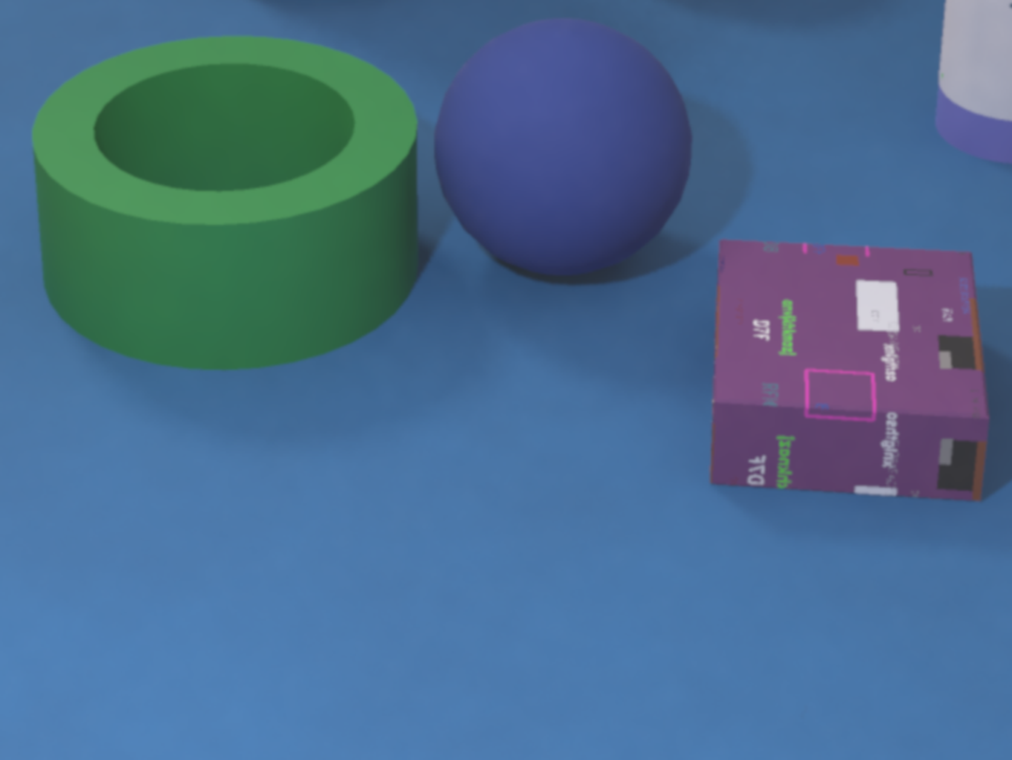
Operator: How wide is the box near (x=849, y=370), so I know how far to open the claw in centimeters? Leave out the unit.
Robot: 6.9
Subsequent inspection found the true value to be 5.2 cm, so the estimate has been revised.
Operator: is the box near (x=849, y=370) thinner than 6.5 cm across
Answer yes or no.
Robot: Yes
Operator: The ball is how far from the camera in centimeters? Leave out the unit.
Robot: 63.9
